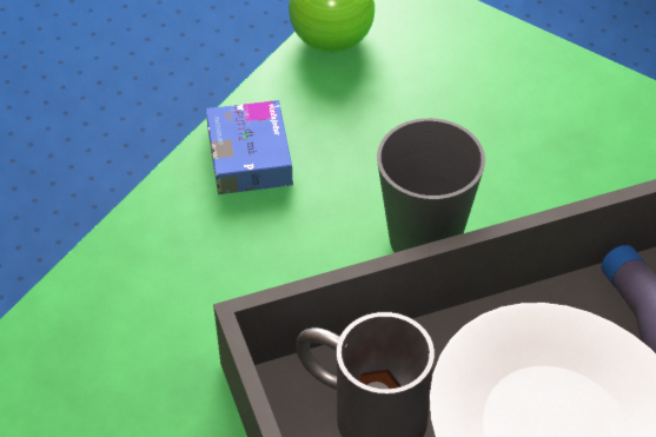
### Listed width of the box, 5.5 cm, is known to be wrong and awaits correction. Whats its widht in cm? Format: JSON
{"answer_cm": 6.1}

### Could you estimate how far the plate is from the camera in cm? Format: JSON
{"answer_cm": 94}

